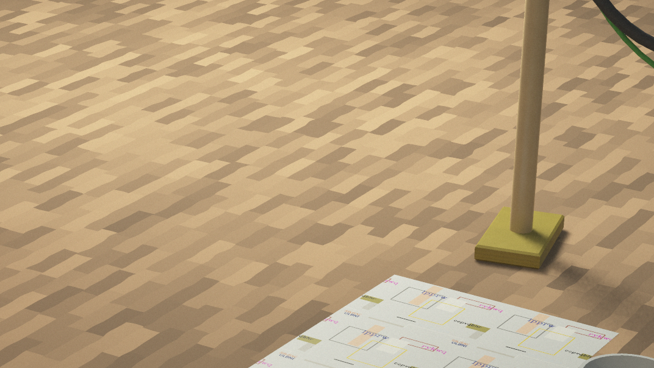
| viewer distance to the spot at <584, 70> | 2.31 m |
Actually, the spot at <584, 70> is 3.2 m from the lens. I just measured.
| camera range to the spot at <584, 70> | 3.2 m |
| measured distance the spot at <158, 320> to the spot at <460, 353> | 0.34 m |
